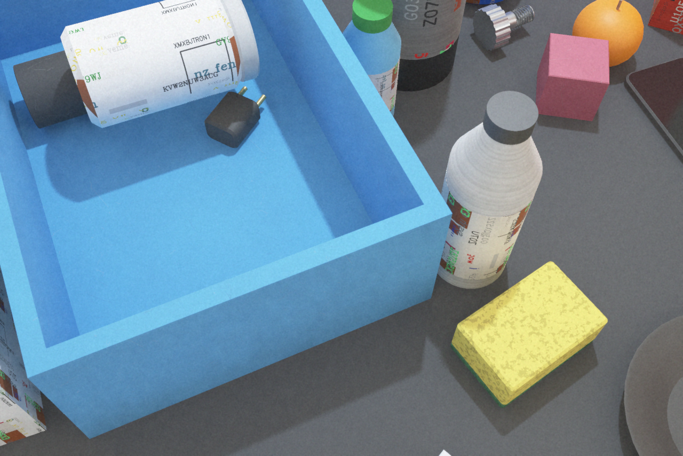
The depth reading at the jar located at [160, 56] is 55 cm.
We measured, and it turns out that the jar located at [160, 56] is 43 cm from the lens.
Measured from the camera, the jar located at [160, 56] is 43 cm away.
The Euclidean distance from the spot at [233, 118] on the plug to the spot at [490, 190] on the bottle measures 19 cm.
